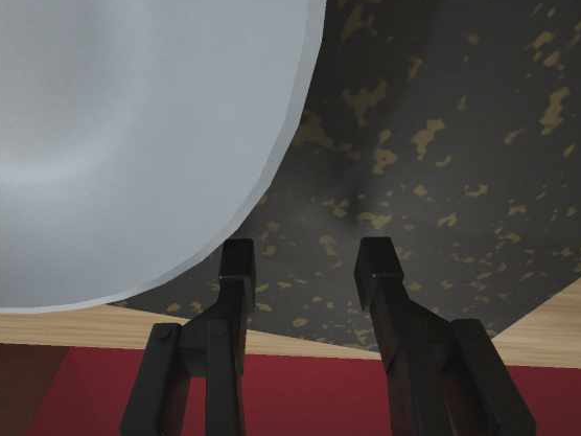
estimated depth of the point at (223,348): 83 mm
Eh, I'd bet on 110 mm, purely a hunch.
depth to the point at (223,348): 83 mm
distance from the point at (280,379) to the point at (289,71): 2492 mm
